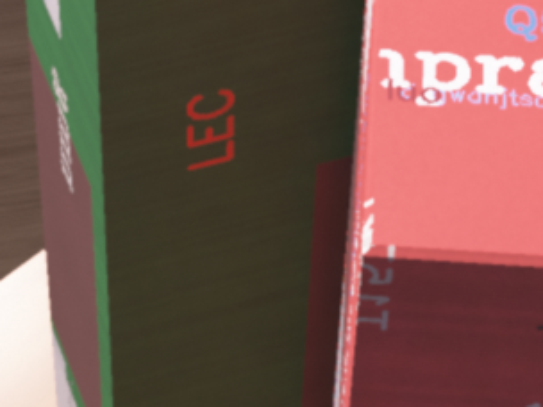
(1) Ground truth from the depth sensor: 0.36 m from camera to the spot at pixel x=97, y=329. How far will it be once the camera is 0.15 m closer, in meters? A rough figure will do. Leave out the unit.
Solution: 0.21
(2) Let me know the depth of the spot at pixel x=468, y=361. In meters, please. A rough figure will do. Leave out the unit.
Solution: 0.24
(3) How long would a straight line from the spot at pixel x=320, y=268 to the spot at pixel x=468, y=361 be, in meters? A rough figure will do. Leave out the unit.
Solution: 0.12
